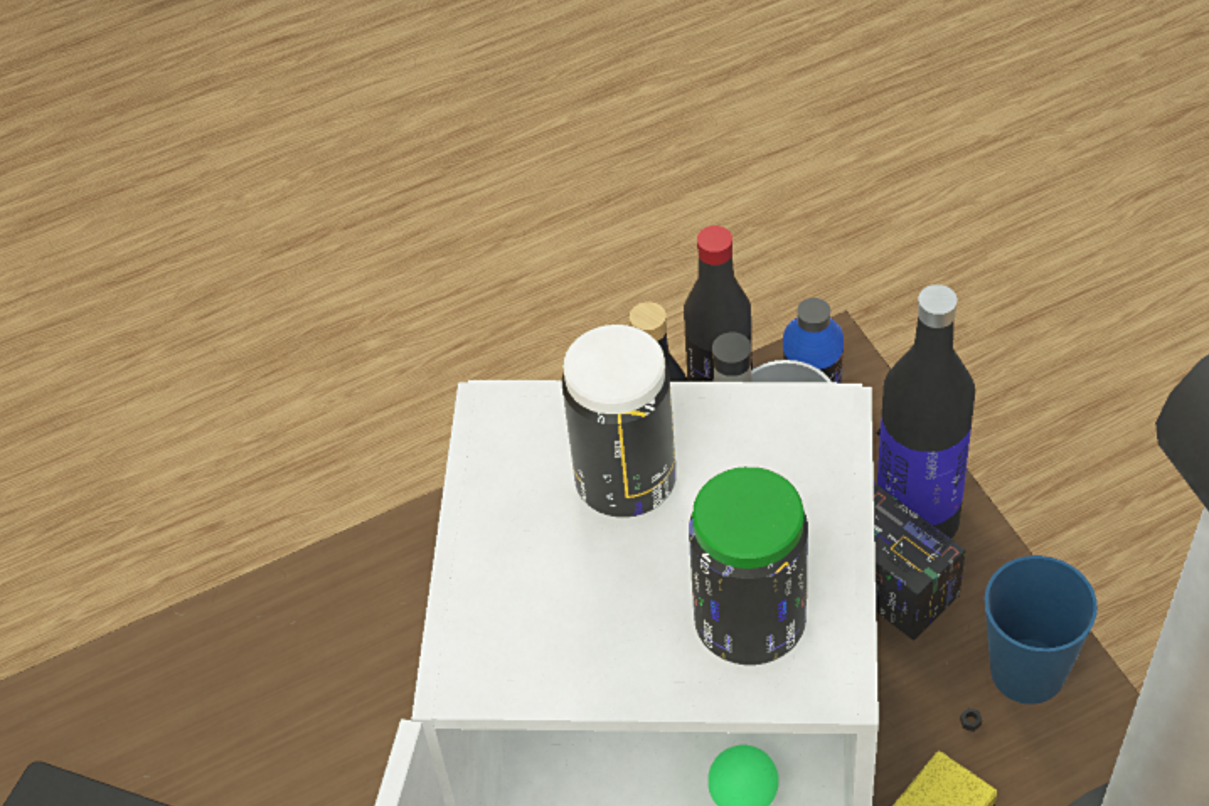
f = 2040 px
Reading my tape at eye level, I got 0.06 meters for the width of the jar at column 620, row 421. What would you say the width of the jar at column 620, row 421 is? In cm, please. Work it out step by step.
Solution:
Real size = 6.0 cm (as stated)
So the width is 6.0 cm.
